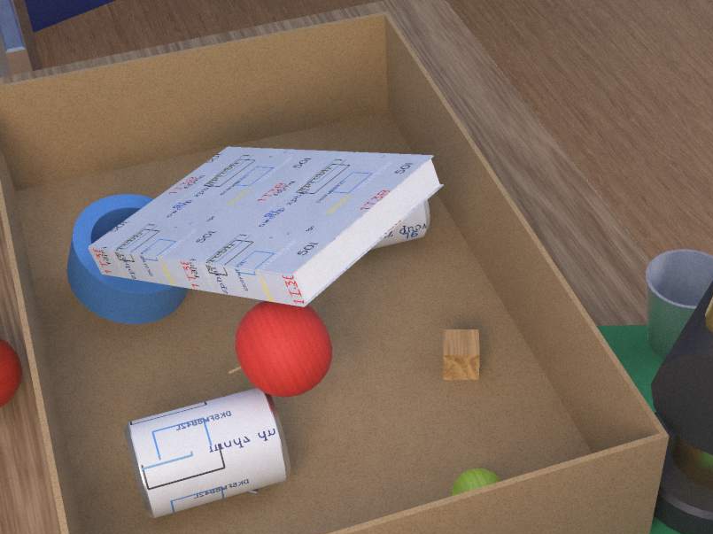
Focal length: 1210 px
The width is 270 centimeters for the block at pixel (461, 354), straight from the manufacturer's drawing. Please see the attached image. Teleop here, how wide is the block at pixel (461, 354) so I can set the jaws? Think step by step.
270 centimeters can't be right, so I'll go by the picture.
Distance from the camera ≈ 100.6 cm
Edges: (443, 354), (479, 354)
Size in pixels = 479 - 443 = 36 px
Actual size = distance from the camera * size in pixels / focal length = 100.6 * 36 / 1210 = 3.0 cm
